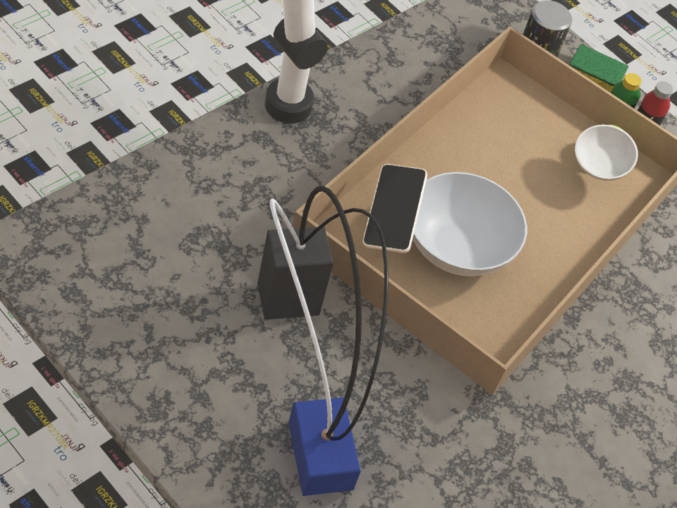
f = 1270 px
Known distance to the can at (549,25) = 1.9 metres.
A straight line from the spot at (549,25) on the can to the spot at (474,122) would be 0.19 metres long.
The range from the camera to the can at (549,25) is 1.9 metres.
